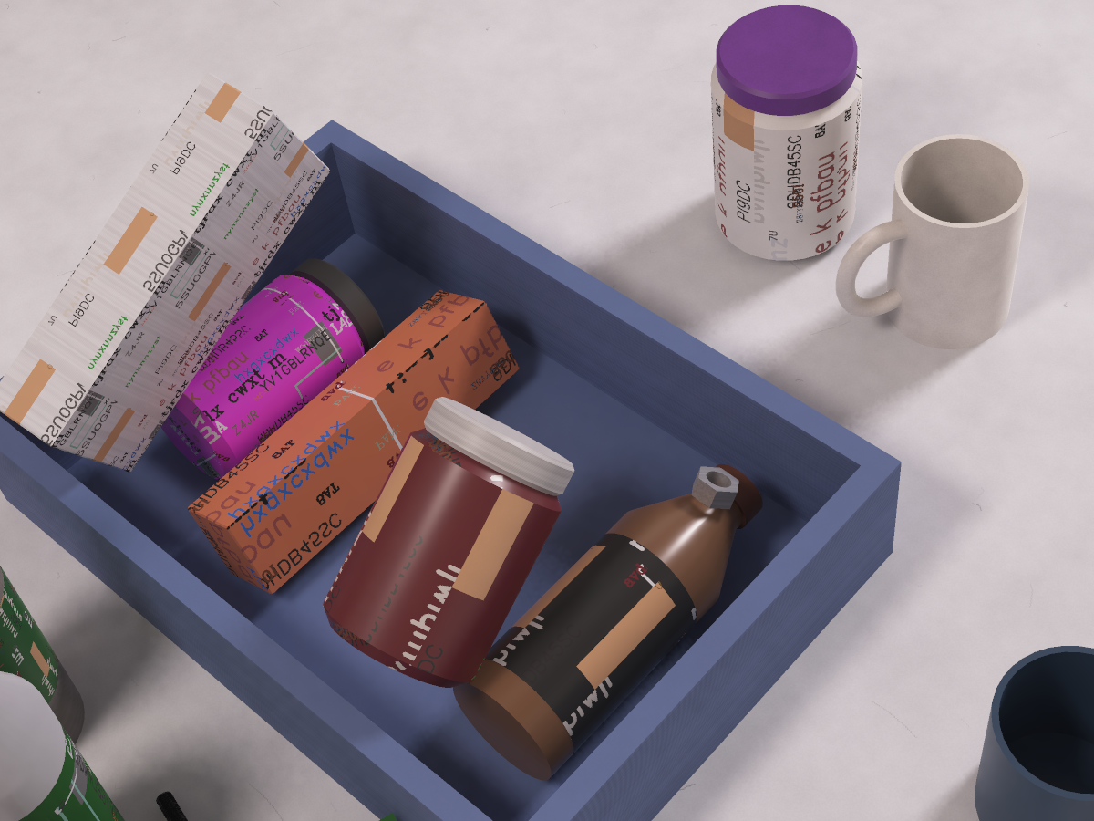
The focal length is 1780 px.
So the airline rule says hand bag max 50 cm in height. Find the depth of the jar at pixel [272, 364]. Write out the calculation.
Real size ≈ 5.6 cm
Endpoints: (230, 323), (302, 407)
Apparent size = sqrt((302 - 230)^2 + (407 - 323)^2) = 111 px
Distance from the camera = focal length * real size / apparent size = 1780 * 5.6 / 111 = 89.8 cm
